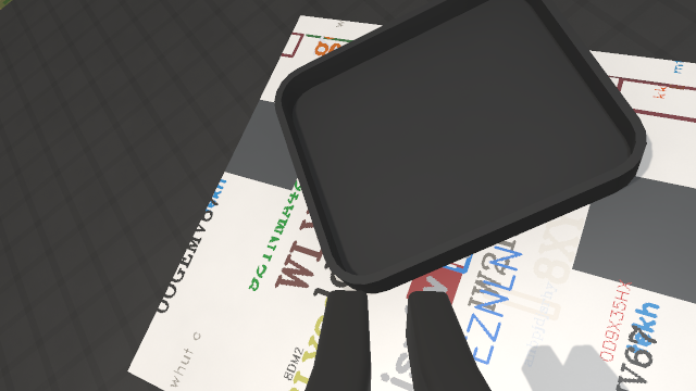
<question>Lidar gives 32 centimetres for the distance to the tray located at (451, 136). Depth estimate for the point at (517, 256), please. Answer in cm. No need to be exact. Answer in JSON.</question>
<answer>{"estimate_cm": 28}</answer>
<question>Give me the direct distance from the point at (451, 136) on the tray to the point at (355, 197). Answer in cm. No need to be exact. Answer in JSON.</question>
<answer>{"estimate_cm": 7}</answer>
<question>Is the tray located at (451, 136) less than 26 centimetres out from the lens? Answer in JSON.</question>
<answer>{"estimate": false}</answer>
